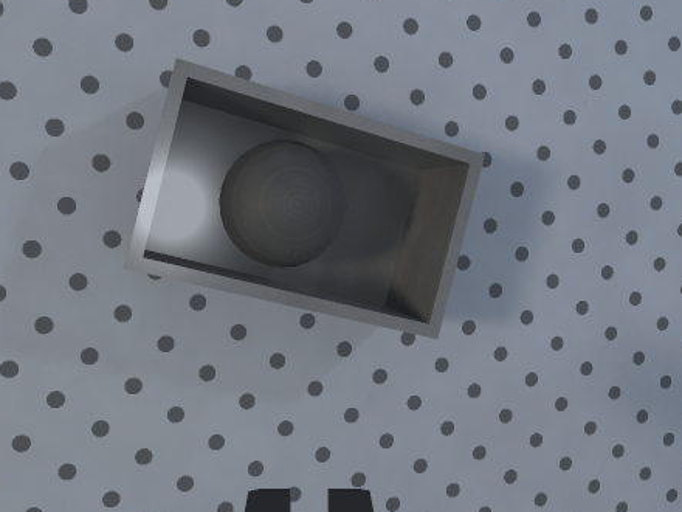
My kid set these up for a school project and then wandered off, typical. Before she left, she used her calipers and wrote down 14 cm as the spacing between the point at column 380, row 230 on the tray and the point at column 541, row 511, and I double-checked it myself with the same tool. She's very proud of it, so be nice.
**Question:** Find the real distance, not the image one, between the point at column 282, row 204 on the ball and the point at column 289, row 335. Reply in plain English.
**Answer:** It comes to 6.7 cm.

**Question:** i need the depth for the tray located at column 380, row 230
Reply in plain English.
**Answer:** 25.1 cm from the camera.

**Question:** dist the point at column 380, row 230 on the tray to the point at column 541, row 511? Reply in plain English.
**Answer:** It comes to 14 cm.

